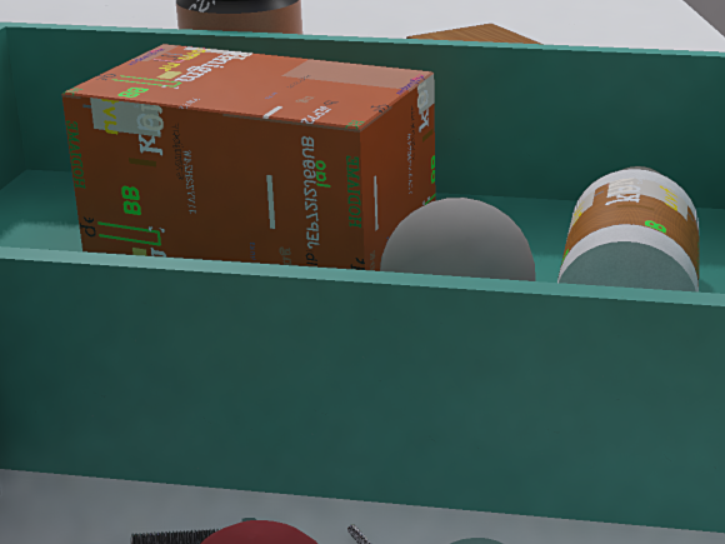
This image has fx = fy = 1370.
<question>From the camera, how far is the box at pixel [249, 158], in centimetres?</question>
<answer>54 cm from the camera.</answer>
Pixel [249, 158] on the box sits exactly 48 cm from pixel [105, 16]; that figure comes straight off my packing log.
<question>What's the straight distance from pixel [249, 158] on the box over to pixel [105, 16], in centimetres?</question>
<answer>The answer is 48 cm.</answer>
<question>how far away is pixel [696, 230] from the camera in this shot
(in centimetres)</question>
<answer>51.3 cm from the camera.</answer>
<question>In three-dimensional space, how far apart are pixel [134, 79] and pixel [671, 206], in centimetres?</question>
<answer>I get 22.9 cm.</answer>
